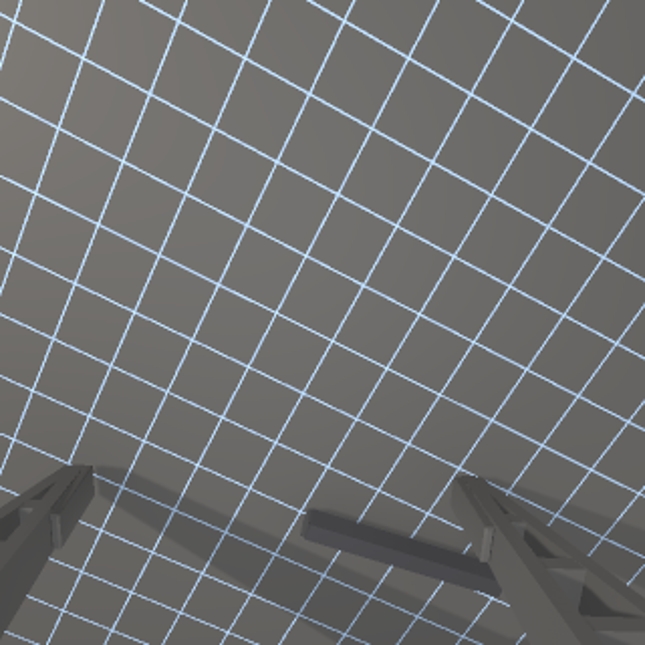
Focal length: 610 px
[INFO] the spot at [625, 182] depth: 0.14 meters
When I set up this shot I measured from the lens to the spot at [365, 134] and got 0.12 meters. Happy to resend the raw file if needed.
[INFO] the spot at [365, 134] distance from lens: 0.12 meters
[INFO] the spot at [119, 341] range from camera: 0.13 meters
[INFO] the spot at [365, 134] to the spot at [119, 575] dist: 0.12 meters
